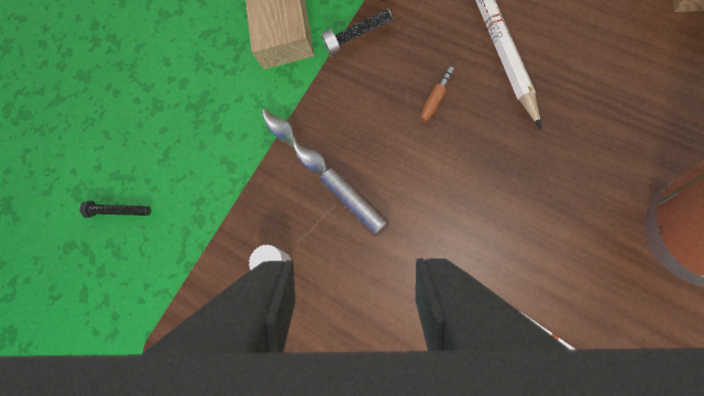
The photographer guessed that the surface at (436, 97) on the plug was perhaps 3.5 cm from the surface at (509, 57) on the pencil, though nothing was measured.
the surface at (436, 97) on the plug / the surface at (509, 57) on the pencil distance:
4.5 cm
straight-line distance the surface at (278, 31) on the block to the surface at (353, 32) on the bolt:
4.5 cm
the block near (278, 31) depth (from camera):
28.3 cm
